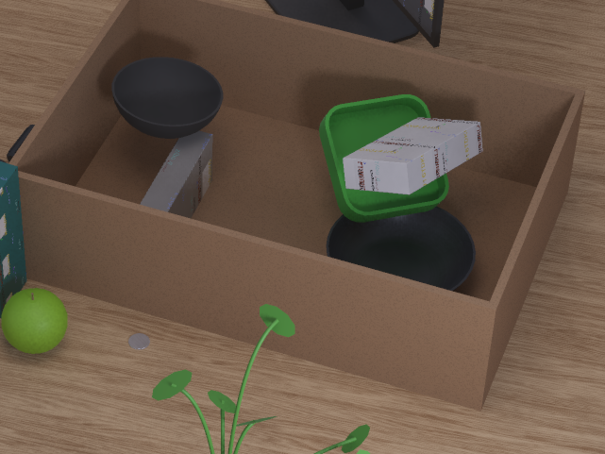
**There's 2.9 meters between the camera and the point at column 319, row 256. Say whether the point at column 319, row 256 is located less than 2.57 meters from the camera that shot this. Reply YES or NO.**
NO

